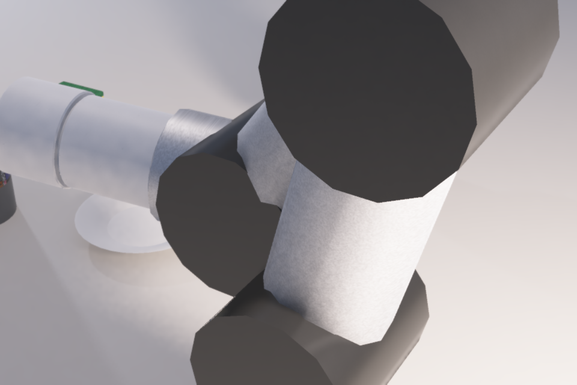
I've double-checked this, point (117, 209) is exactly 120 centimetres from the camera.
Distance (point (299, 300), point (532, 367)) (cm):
43.6
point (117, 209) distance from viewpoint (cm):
120
